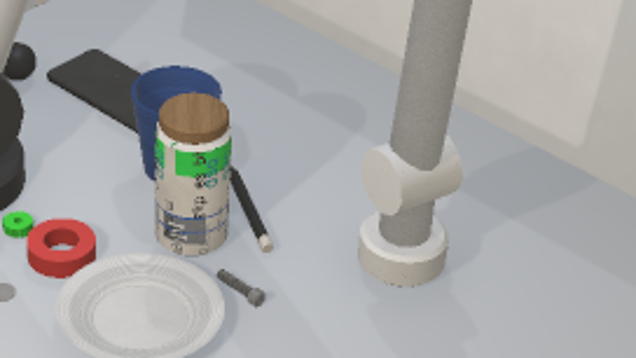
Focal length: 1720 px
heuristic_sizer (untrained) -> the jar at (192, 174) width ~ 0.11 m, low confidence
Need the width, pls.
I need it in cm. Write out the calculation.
Distance ≈ 151.0 cm
Opposite edges: (155, 174), (227, 174)
Span in the image = 227 - 155 = 72 px
Actual span = distance * span in the image / focal length = 151.0 * 72 / 1720 = 6.3 cm
